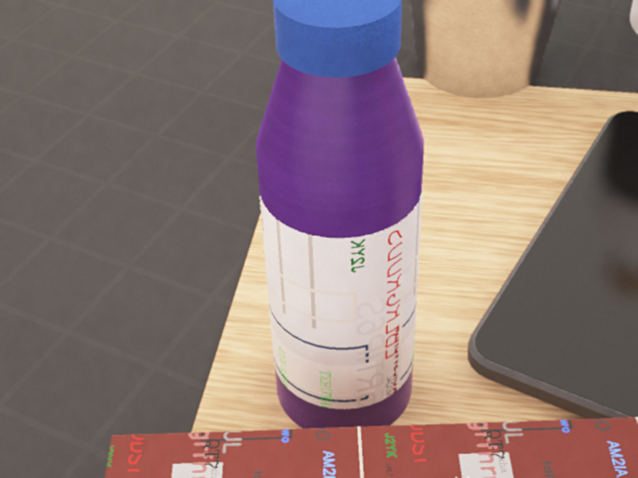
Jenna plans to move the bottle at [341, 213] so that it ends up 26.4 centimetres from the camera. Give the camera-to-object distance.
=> I'd estimate 25.3 centimetres.
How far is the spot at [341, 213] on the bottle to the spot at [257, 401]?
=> Around 9.7 centimetres, point to point.
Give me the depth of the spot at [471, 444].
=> About 25.7 centimetres.
